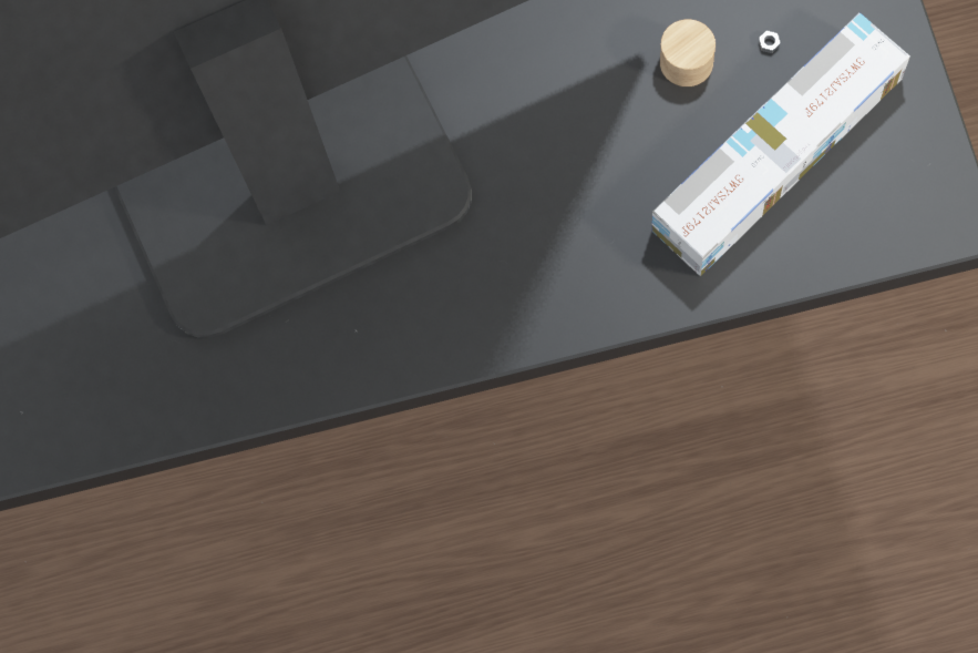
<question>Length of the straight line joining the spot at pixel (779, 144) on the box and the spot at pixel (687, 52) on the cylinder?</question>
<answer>About 0.09 m</answer>
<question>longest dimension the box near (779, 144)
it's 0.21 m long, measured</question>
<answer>0.21 m</answer>
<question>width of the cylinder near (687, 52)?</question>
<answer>About 0.04 m</answer>
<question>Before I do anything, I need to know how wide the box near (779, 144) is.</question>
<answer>About 0.05 m</answer>
